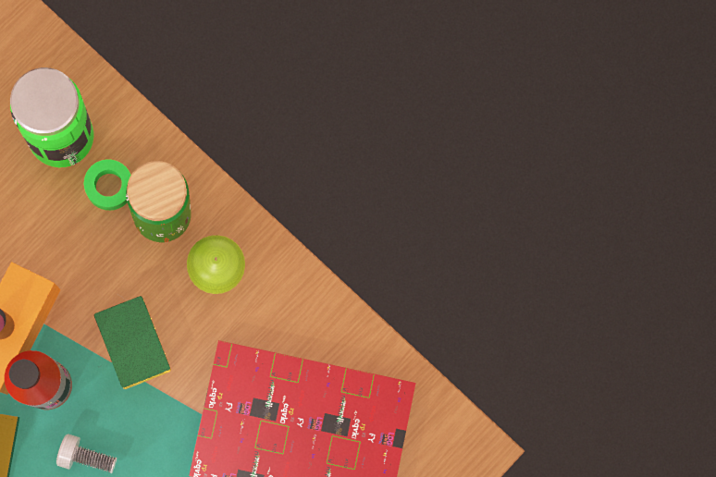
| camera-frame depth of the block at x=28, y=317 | 1.32 metres |
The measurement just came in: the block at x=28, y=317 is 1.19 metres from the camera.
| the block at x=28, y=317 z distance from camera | 1.19 metres |
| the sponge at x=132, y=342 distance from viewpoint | 1.21 metres |
